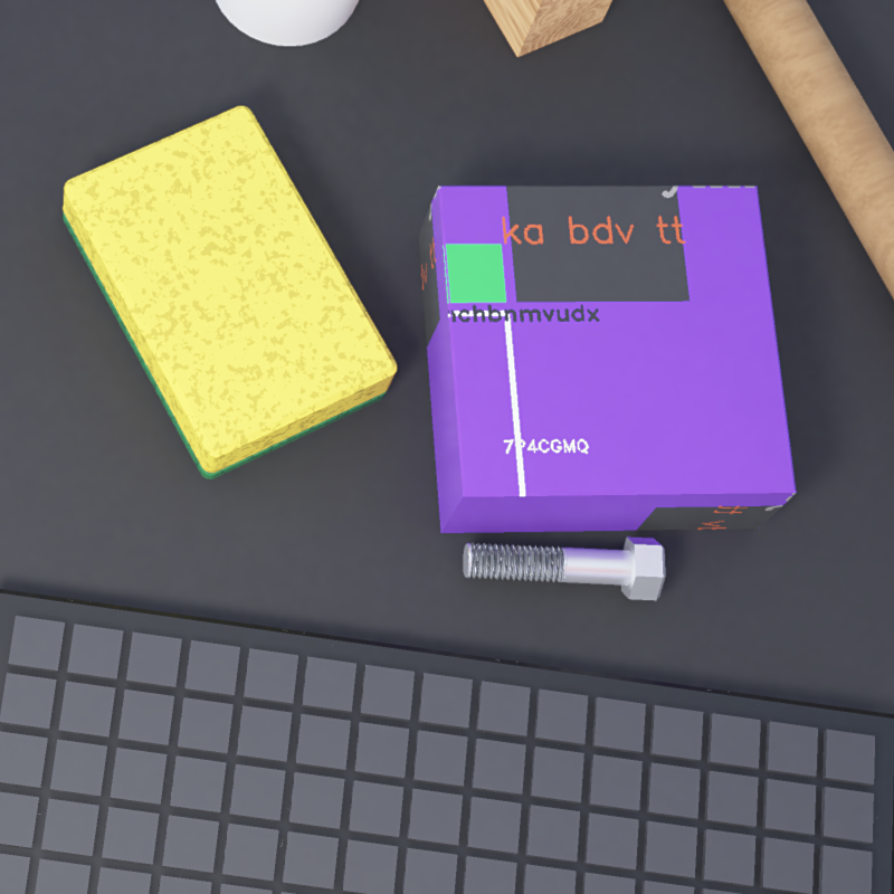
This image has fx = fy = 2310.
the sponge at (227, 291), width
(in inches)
Roughly 2.9 inches.

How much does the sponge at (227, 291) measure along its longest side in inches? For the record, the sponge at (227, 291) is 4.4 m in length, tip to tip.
It looks closer to 4.4 inches, so I'd double-check that 4.4 m.

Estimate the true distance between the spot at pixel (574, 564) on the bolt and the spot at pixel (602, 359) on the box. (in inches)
Roughly 2.7 inches.

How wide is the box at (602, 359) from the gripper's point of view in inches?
Roughly 4.6 inches.

